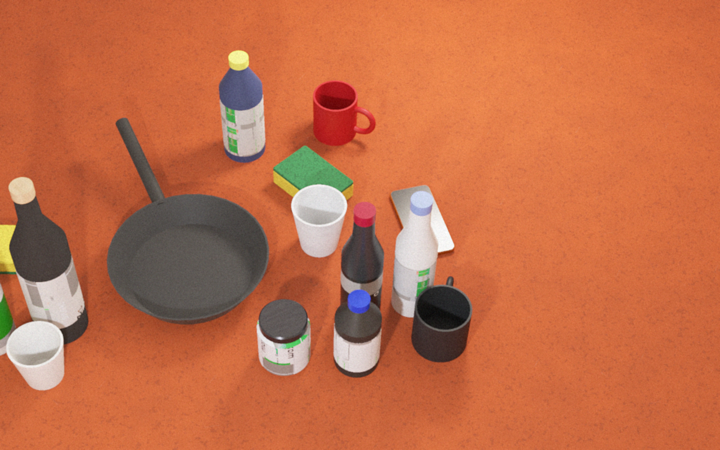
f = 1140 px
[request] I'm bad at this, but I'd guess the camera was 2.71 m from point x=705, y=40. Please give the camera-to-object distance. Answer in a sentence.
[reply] Seen from the camera, point x=705, y=40 lies at a depth of 2.11 m.
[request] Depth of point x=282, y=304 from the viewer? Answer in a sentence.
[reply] In camera coordinates, point x=282, y=304 has a depth of 1.58 m.
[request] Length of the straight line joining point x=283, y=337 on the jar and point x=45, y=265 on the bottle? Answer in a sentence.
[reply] The straight-line distance between point x=283, y=337 on the jar and point x=45, y=265 on the bottle is 0.33 m.
